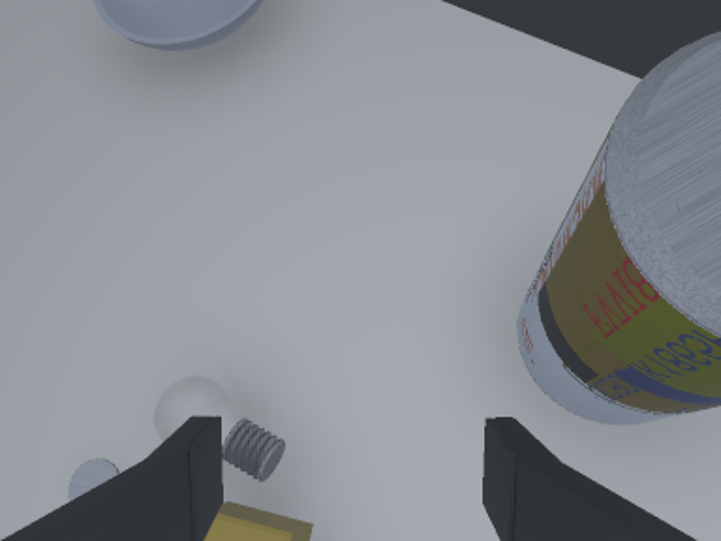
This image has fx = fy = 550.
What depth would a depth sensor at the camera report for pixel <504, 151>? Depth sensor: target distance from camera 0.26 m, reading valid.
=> 0.26 m
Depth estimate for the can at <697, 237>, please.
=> 0.099 m
